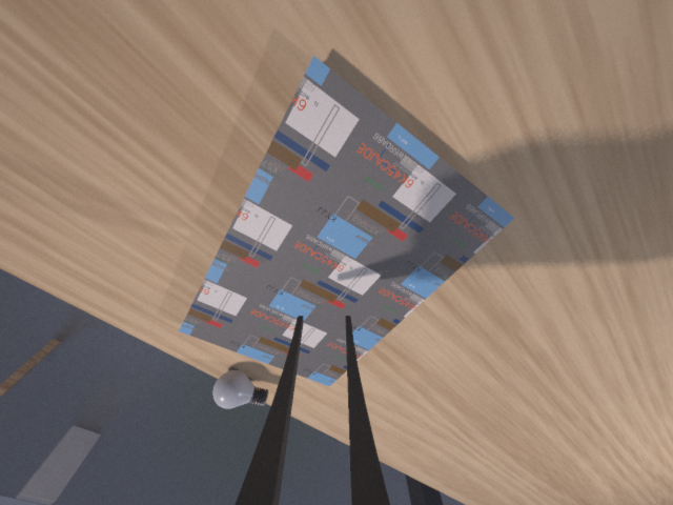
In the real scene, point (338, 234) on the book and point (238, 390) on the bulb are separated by 163 millimeters, point to point.
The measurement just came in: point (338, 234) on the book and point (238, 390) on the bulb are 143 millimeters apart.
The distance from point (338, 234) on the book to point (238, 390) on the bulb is 143 millimeters.
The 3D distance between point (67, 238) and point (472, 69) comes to 217 millimeters.
